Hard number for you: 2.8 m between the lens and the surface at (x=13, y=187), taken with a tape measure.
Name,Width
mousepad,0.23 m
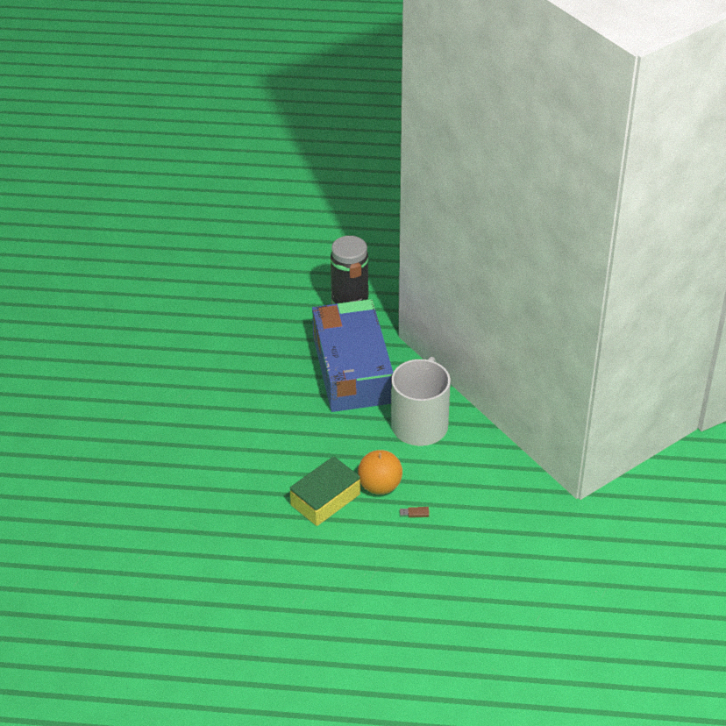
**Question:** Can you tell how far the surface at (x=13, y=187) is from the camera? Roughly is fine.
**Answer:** 2.8 m

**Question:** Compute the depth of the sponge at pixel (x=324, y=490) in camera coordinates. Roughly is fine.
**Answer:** 2.2 m

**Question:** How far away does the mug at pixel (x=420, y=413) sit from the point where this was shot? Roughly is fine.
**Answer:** 2.3 m

